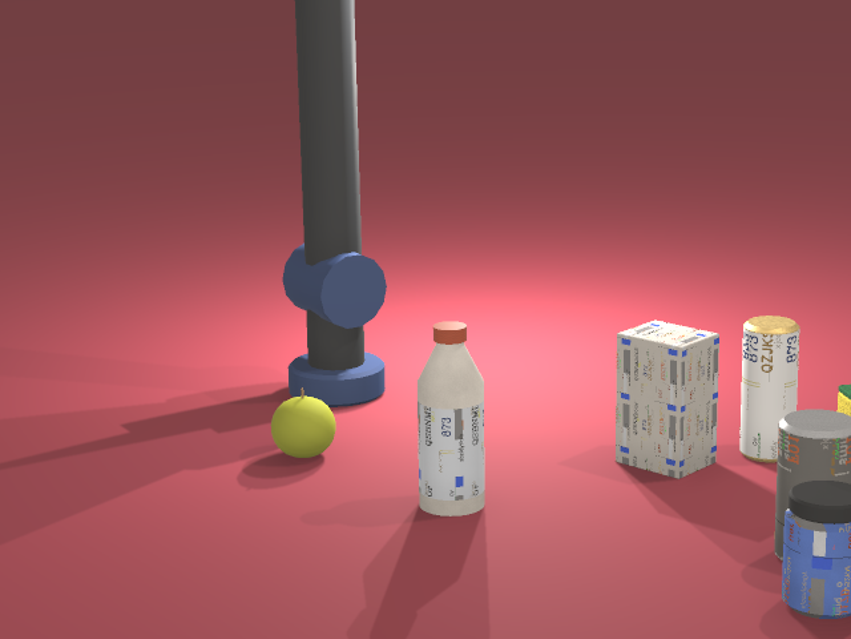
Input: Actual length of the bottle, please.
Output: 18 centimetres
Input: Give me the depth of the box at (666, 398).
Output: 184 centimetres
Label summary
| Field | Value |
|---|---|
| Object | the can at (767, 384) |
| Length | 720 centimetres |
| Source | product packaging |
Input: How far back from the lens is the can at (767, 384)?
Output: 187 centimetres
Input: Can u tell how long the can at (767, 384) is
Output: That 720 centimetres doesn't fit this picture. I'd estimate 14 centimetres.
